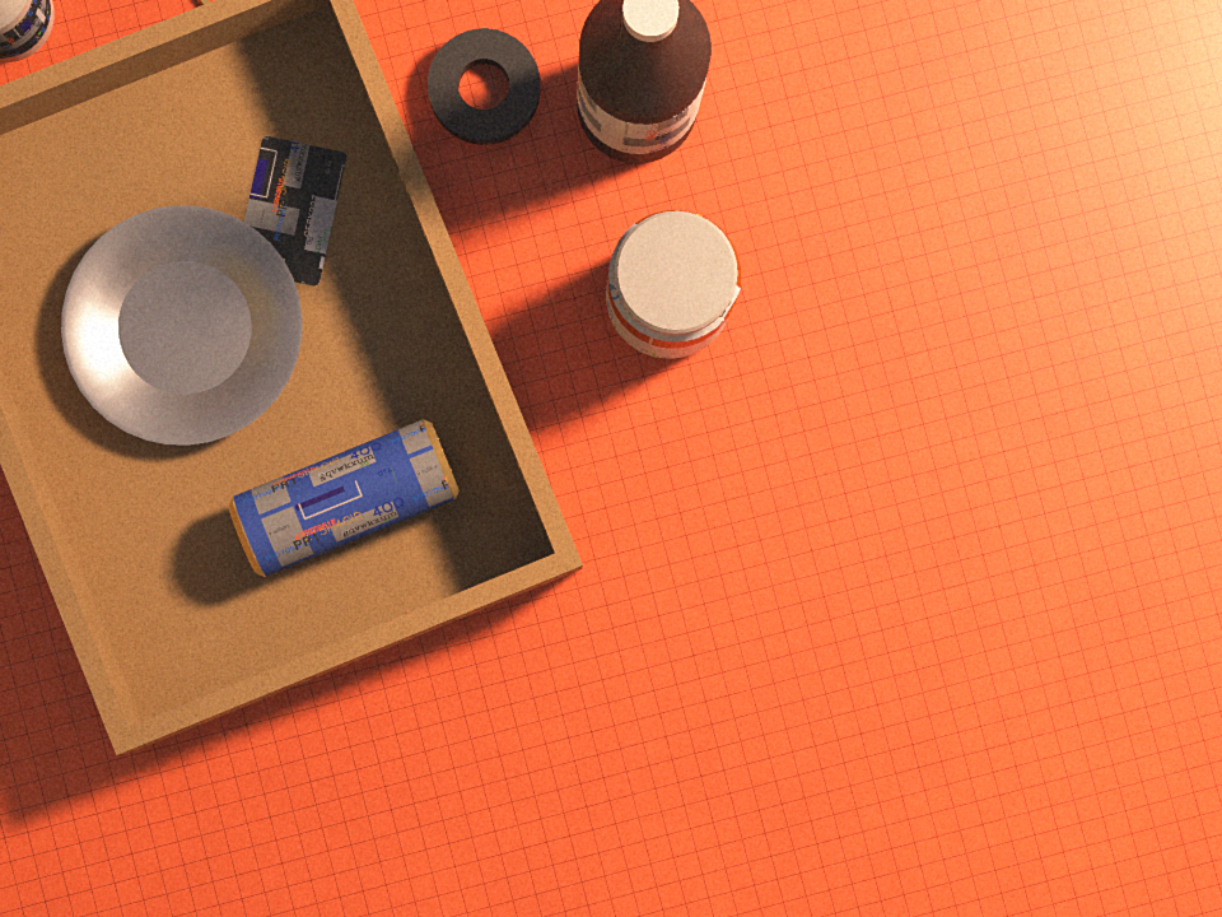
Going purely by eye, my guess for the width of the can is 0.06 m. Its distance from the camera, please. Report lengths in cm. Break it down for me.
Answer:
Real size: about 5.2 cm
Endpoints: (327, 459), (359, 538)
Apparent size = sqrt((359 - 327)^2 + (538 - 459)^2) = 85 px
Focal length: about 3370 px
Depth = focal length * real size / apparent size = 3370 * 5.2 / 85 = 206.2 cm
